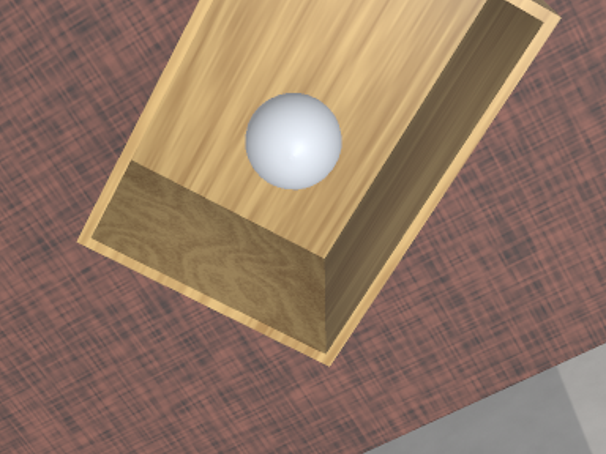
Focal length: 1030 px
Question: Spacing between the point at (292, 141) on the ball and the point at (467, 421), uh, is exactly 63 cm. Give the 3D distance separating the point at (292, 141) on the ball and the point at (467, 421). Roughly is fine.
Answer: The stated value is 63 cm.

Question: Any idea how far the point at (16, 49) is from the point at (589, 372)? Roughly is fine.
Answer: 66 cm

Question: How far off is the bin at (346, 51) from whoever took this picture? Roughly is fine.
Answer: Depth: 37 cm.

